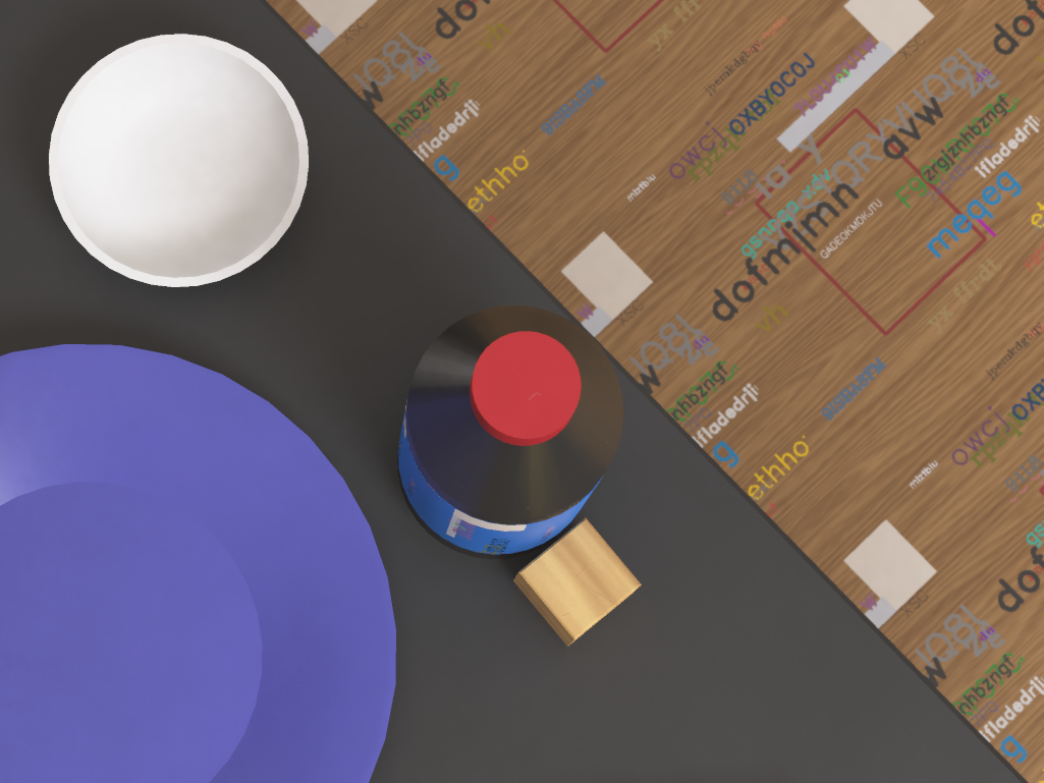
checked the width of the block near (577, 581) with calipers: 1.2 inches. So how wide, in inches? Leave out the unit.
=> 1.2
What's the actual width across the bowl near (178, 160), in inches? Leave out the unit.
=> 3.3
